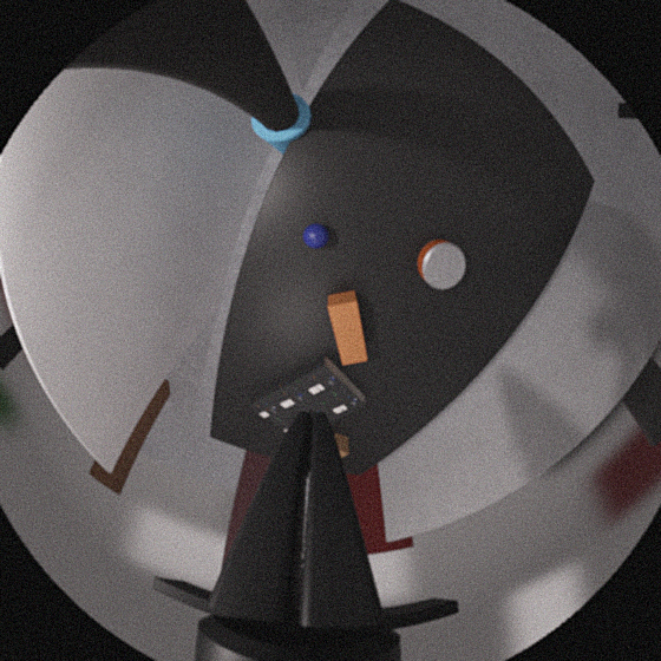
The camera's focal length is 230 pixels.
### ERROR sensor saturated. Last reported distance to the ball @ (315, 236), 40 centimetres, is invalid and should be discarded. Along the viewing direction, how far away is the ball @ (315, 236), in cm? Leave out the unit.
32

